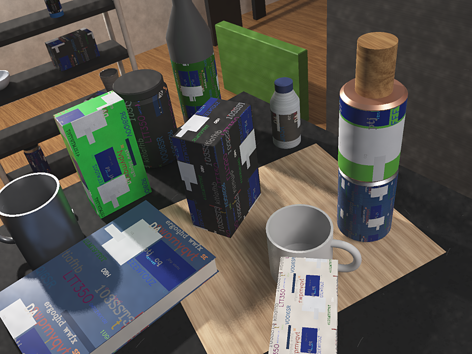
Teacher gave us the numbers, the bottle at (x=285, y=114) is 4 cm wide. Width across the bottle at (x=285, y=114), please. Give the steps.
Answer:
True span = 4.0 cm (your figure)
So the width is 4.0 cm.
